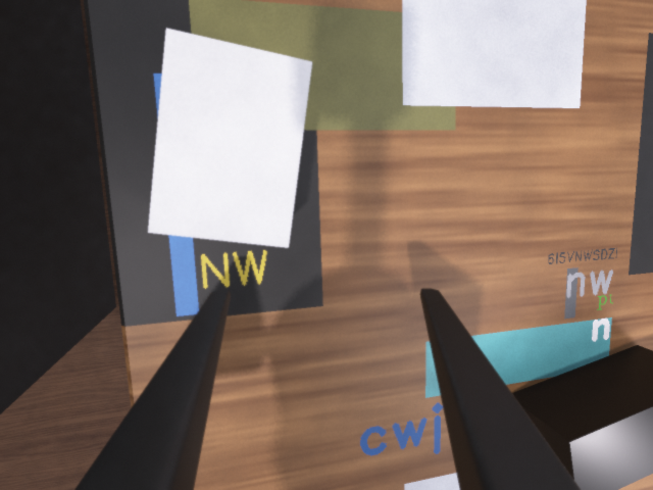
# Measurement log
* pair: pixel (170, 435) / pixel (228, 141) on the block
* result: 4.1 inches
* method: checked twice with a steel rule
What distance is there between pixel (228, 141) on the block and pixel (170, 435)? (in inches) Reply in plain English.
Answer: The 3D distance between pixel (228, 141) on the block and pixel (170, 435) comes to 4.1 inches.
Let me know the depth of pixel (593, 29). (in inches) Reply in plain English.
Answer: The camera sees pixel (593, 29) at a depth of 9.8 inches.
